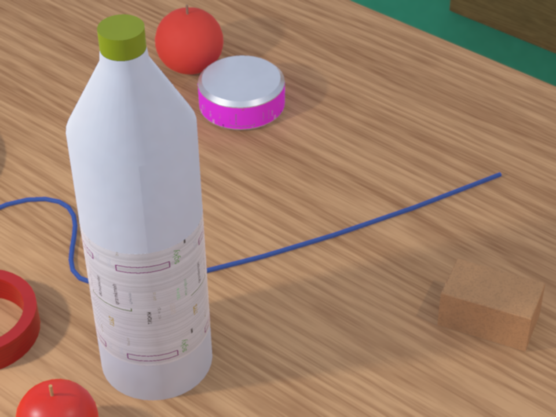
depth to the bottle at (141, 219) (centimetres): 84.3
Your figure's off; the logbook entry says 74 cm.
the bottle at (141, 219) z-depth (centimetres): 74
